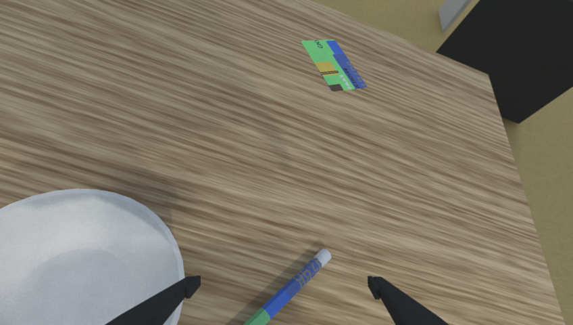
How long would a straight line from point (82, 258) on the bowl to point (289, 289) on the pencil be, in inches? 5 in
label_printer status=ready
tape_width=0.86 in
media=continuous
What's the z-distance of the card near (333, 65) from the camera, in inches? 15 in
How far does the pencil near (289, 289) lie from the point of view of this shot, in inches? 9 in
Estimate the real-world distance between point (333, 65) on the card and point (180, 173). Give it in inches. 9 in
